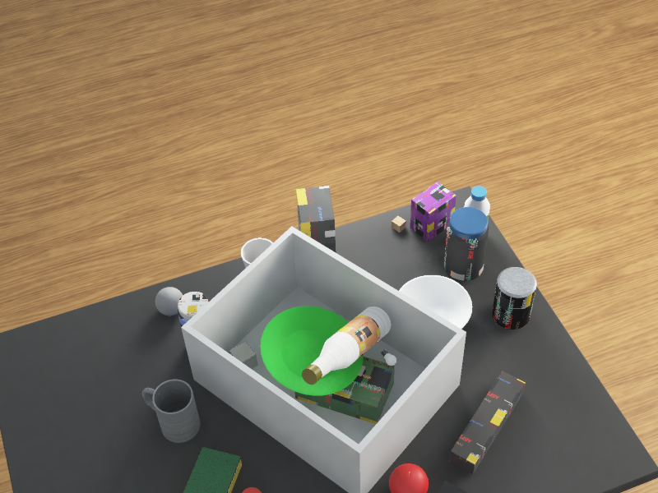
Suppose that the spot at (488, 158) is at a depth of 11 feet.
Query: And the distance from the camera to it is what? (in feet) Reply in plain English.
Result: The range from the camera to the spot at (488, 158) is 11 feet.
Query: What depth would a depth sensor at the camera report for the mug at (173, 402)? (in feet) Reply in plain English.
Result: The z-distance from the camera to the mug at (173, 402) is 6.2 feet.
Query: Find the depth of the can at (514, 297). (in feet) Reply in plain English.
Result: The depth of the can at (514, 297) is 6.4 feet.
